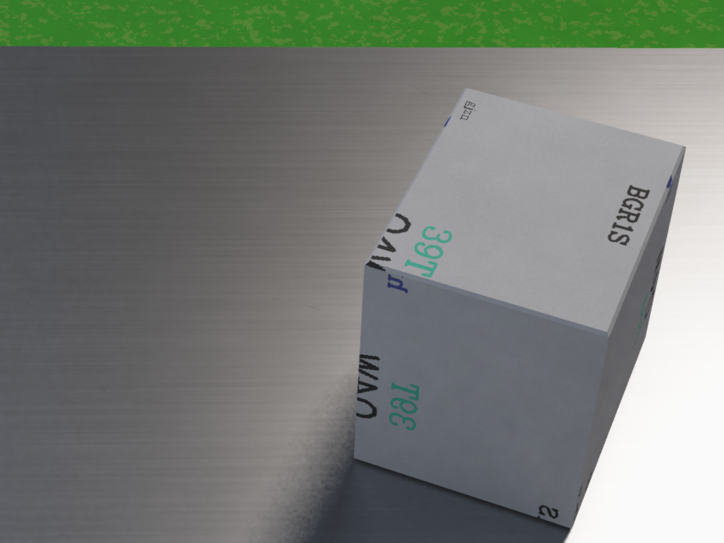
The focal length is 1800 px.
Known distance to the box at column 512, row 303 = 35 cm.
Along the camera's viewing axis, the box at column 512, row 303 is 35 cm out.
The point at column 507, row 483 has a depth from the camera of 38.4 cm.
